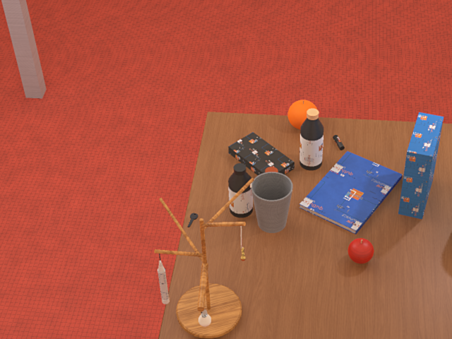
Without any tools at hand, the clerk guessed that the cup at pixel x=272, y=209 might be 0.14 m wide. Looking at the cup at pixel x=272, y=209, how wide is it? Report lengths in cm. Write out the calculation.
Distance from the camera ≈ 184.8 cm
Edge pixels: (253, 198), (289, 205)
Size in the image = √((289 − 253)² + (205 − 198)²) = 37 px
Focal length ≈ 870 px
Real size = distance from the camera × size in the image / focal length = 184.8 × 37 / 870 = 7.9 cm
